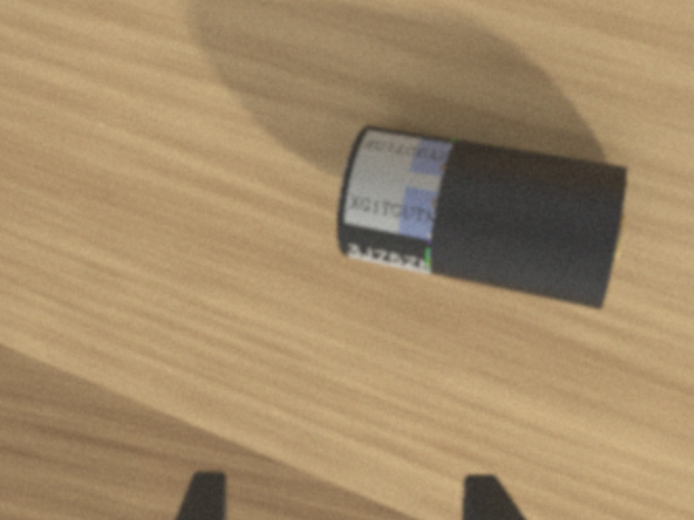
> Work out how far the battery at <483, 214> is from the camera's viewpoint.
about 19.4 cm
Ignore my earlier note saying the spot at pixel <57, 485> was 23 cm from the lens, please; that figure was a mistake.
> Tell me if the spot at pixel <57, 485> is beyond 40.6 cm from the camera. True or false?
false
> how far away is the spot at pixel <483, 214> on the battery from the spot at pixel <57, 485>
about 22.9 cm
